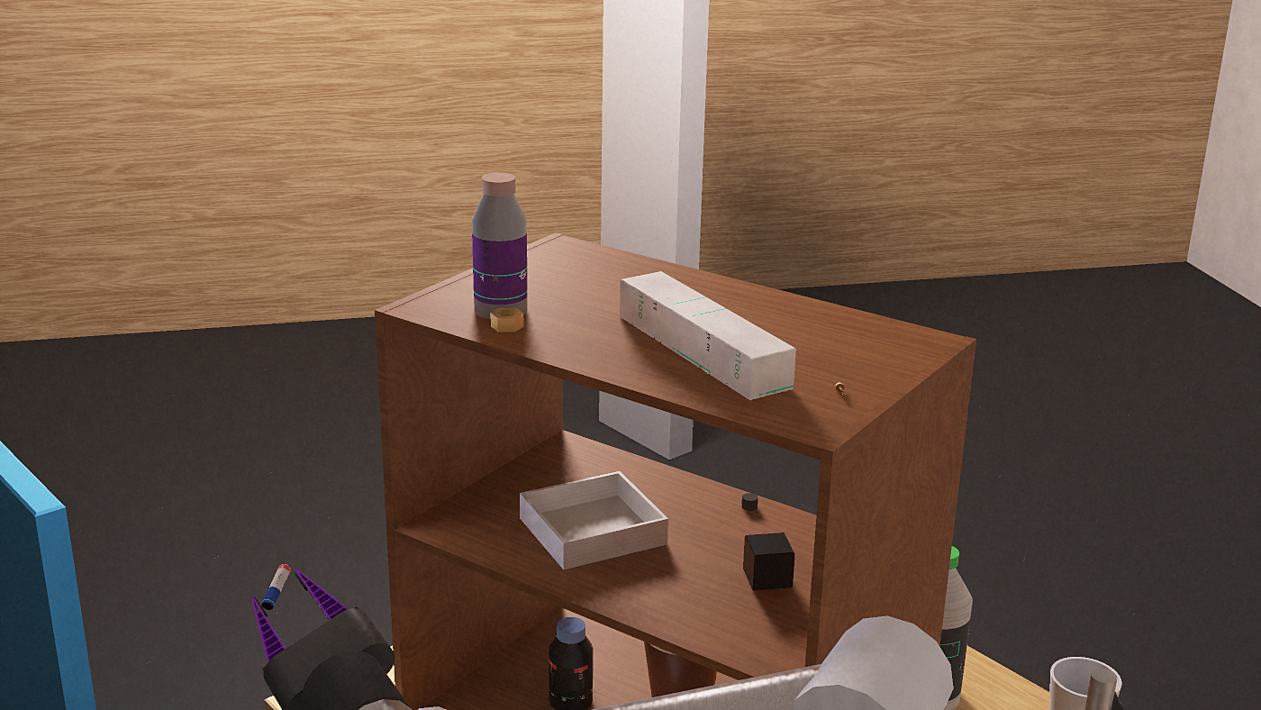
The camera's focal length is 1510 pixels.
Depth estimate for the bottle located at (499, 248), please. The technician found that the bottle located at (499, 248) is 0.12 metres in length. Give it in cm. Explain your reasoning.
Real size = 12.0 cm, as given
Edges: (498, 173), (500, 306)
Apparent size = √((500 - 498)² + (306 - 173)²) = 133 px
Depth = focal length × real size / apparent size = 1510 × 12.0 / 133 = 136.2 cm
